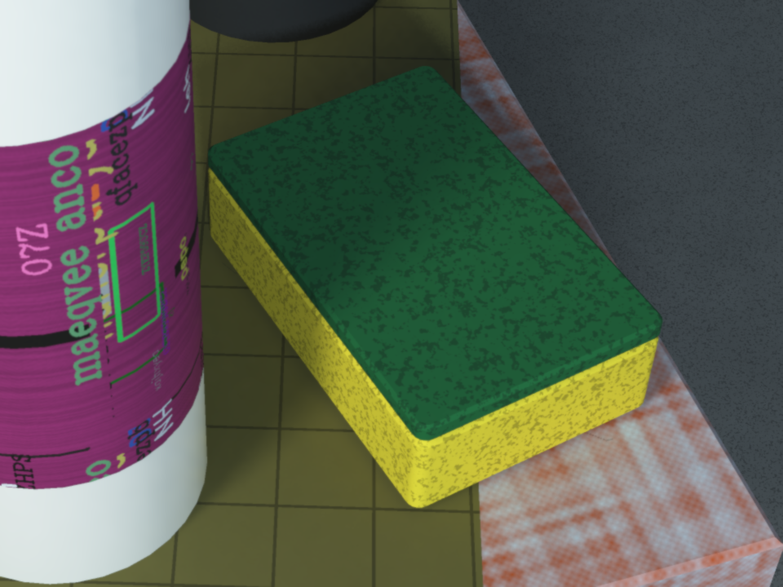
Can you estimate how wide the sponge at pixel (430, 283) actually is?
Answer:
8 cm.
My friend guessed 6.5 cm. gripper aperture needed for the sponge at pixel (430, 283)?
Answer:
8 cm.
